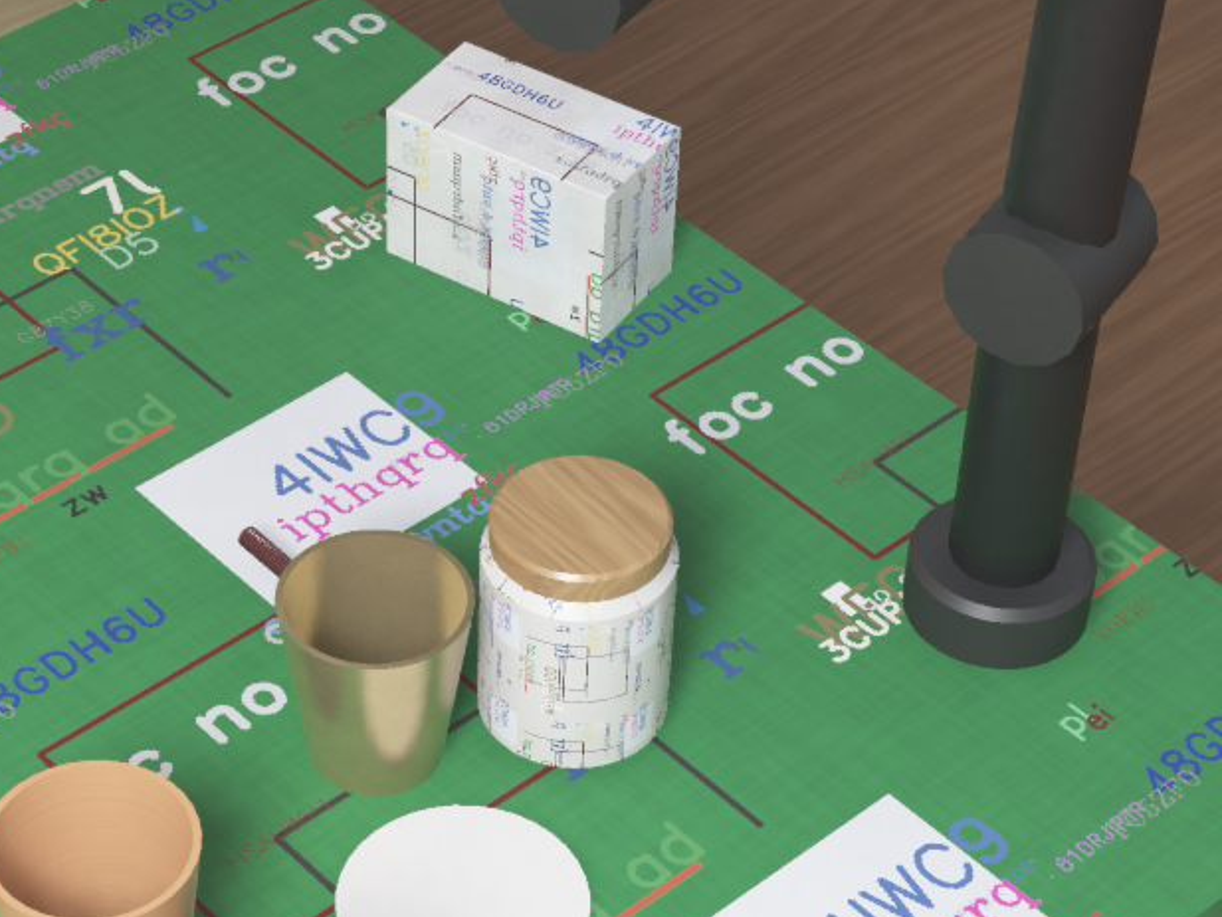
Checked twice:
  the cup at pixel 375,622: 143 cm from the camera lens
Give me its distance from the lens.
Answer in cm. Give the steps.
Distance from the camera ~ 143.0 cm, as given
There's nothing to calculate: the depth is 143.0 cm.
